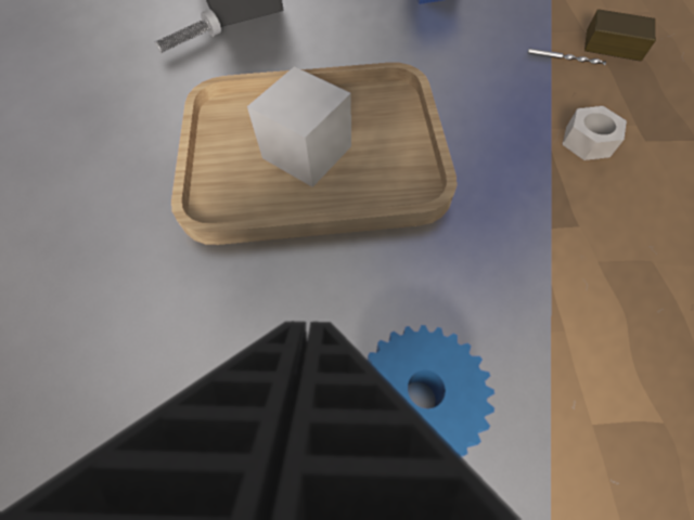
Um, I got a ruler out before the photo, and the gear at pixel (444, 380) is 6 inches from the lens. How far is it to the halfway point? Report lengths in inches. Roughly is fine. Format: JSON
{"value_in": 3}

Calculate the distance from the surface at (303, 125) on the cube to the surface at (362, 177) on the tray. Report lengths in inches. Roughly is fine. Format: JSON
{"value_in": 2}

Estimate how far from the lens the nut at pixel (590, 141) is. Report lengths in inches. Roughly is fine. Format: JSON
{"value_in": 9}

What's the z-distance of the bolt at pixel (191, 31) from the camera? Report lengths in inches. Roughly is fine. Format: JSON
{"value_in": 11}

